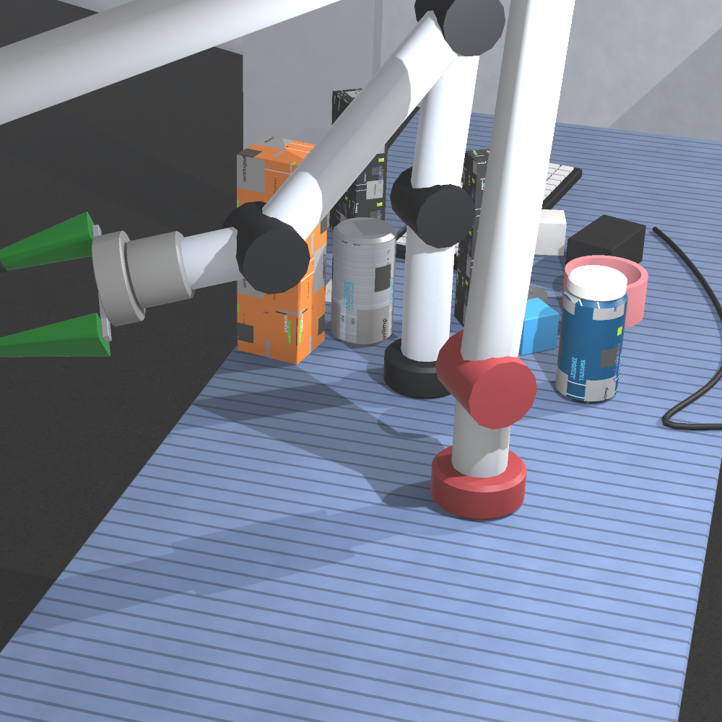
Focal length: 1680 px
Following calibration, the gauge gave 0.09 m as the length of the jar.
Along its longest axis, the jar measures 0.09 m.
